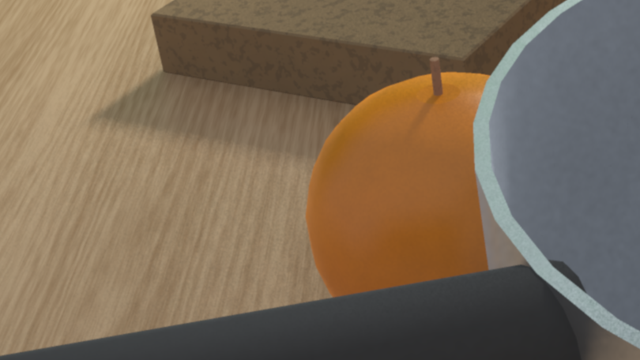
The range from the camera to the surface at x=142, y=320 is 42 cm.
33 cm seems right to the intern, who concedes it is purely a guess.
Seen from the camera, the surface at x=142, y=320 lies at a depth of 42 cm.
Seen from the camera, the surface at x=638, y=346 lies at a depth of 19 cm.
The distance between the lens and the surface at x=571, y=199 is 31 cm.
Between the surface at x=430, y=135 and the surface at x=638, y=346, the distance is 16 cm.
